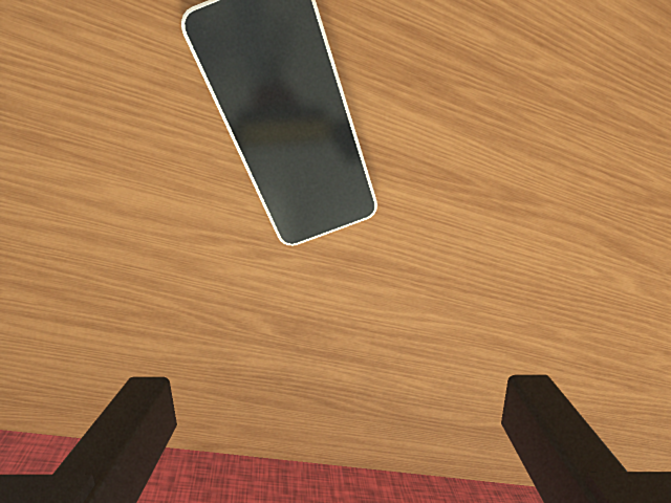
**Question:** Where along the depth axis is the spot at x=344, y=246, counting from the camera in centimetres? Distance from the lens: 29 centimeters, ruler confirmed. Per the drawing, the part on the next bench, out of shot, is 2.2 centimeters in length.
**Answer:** 29 centimeters

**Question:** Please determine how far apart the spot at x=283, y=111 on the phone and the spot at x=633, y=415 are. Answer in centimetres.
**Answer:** 49.2 centimeters

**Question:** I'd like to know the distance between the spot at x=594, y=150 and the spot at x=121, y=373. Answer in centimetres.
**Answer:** 40 centimeters

